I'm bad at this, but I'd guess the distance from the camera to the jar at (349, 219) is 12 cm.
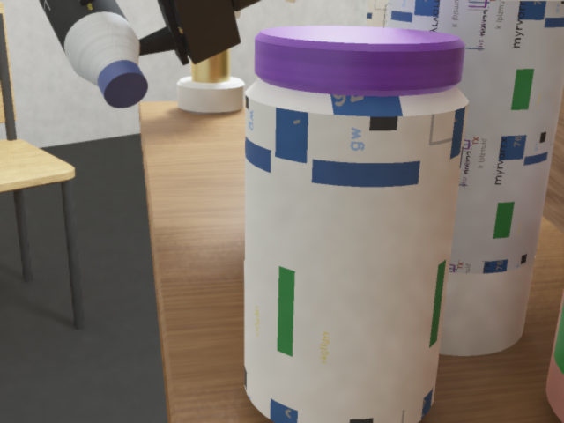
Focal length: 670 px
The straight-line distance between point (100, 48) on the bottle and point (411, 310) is 30.2 cm.
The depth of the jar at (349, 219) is 20.2 cm.
